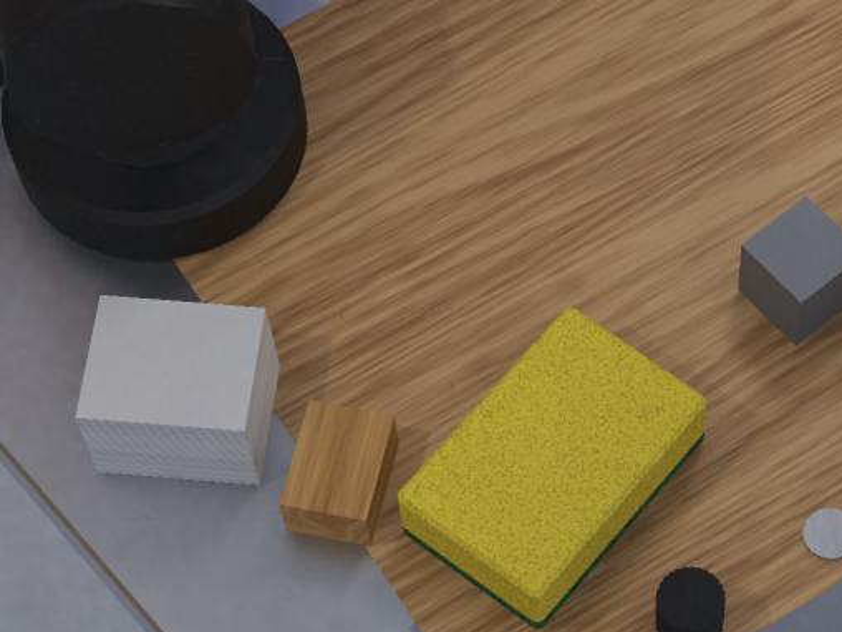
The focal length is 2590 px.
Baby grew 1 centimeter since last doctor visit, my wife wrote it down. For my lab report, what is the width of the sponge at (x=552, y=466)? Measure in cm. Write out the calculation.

Depth ≈ 102.0 cm
Edge pixels: (481, 403), (627, 528)
Apparent size = √((627 − 481)² + (528 − 403)²) = 192 px
Real size = depth × apparent size ÷ focal length = 102.0 × 192 ÷ 2590 = 7.6 cm
